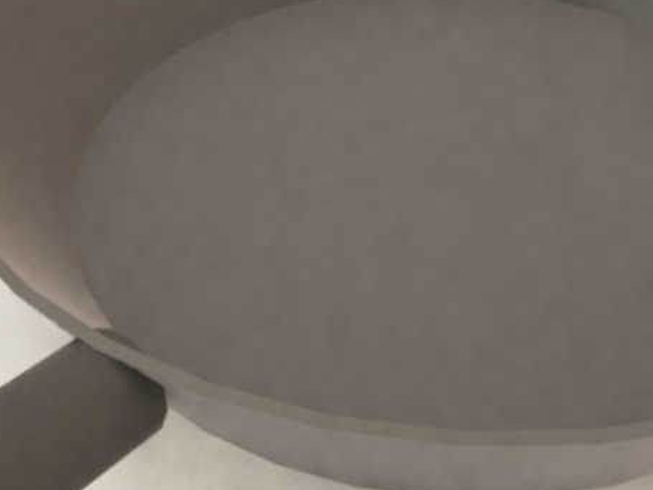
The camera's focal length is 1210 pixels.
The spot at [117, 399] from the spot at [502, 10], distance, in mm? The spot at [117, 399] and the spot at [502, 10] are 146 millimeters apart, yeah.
146 millimeters
